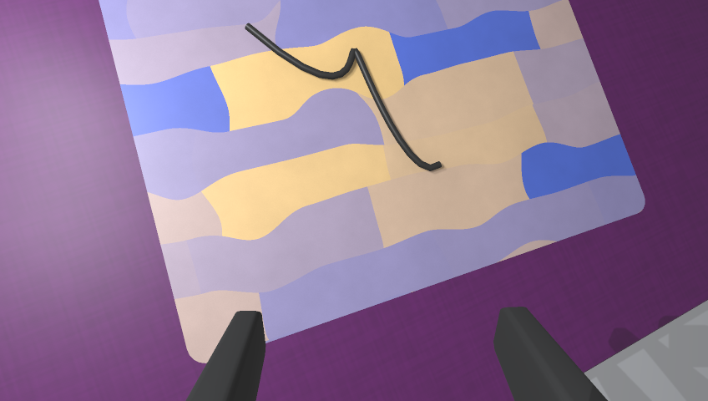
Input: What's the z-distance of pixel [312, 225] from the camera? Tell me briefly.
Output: Relative to the camera, pixel [312, 225] sits at a depth of 35.8 cm.
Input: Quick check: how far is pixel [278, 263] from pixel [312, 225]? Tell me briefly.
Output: The segment joining pixel [278, 263] and pixel [312, 225] has a length of 4.5 cm.
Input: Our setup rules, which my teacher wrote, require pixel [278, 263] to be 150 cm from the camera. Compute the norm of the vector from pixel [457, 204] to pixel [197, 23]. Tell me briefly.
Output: Straight-line distance, pixel [457, 204] to pixel [197, 23]: 29.9 cm.
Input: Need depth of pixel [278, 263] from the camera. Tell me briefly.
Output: Relative to the camera, pixel [278, 263] sits at a depth of 34.7 cm.
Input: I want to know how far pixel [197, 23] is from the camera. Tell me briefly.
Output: The depth of pixel [197, 23] is 36.9 cm.
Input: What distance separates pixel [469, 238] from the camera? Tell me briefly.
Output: The z-distance from the camera to pixel [469, 238] is 38.4 cm.
